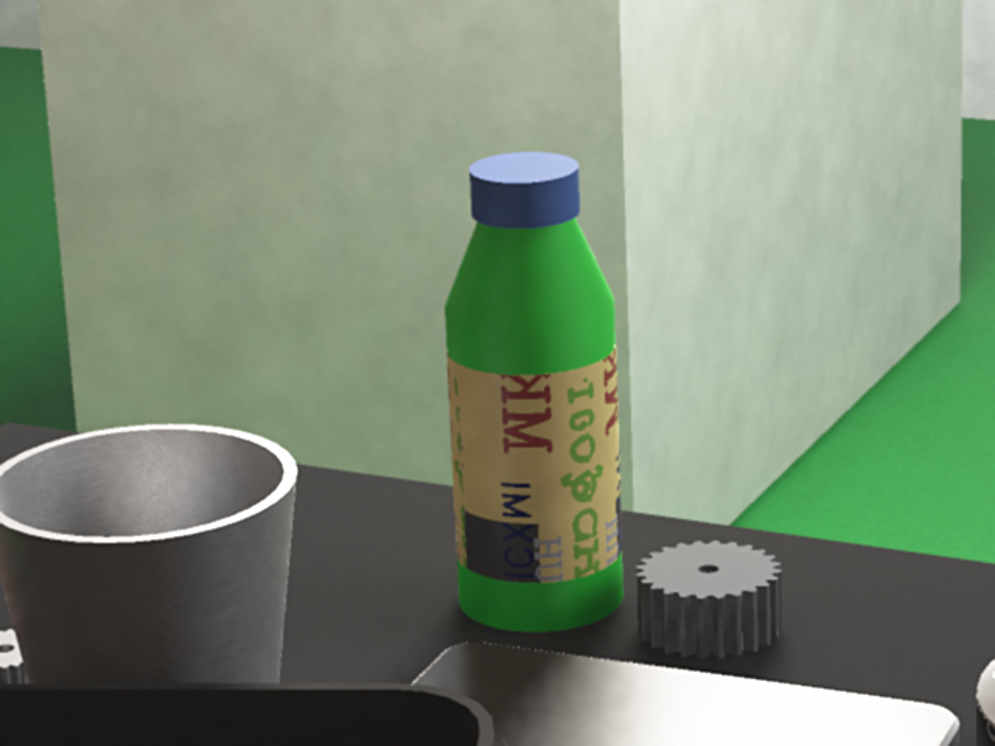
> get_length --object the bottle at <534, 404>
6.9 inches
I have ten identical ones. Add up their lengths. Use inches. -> 69 inches
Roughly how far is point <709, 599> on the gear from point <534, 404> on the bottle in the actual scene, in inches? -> roughly 3.7 inches
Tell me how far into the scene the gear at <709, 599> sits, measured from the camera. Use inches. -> roughly 44 inches
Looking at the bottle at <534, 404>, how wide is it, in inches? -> roughly 2.4 inches
